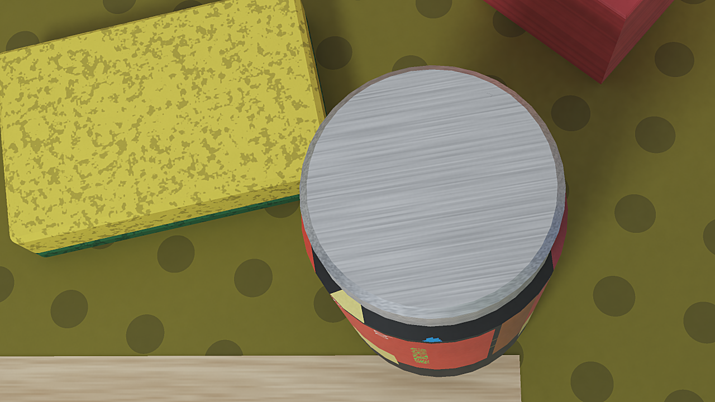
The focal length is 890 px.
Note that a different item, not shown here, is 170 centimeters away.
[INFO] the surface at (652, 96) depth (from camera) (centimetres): 32
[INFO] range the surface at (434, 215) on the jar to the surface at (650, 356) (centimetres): 13.4
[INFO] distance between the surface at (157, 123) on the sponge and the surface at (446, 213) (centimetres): 14.6
